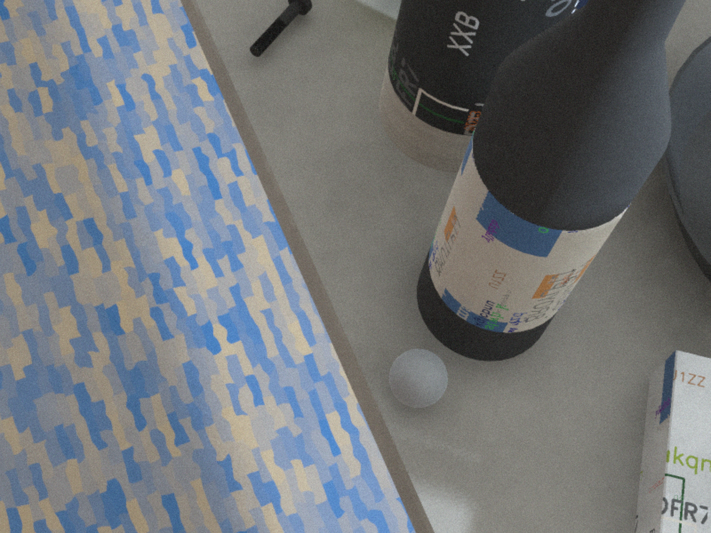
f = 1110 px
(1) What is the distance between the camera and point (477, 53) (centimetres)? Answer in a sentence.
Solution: Point (477, 53) is at a depth of 55.6 cm.
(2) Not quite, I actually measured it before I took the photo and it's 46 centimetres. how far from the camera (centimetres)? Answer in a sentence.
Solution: The distance between the lens and point (477, 53) is 46 cm.
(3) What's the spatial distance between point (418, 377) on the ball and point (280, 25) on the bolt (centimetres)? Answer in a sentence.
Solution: The distance from point (418, 377) on the ball to point (280, 25) on the bolt is 20.3 cm.
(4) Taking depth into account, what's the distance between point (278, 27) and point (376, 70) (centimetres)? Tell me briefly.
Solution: Straight-line distance, point (278, 27) to point (376, 70): 5.4 cm.
